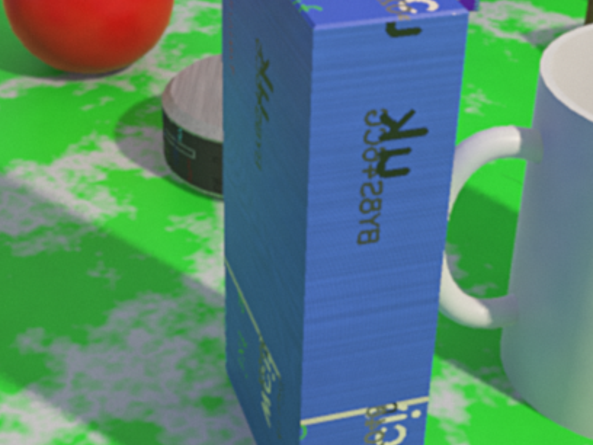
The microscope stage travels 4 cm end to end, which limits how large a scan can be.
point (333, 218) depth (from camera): 32 cm
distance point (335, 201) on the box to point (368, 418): 7.5 cm
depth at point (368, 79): 30.2 cm
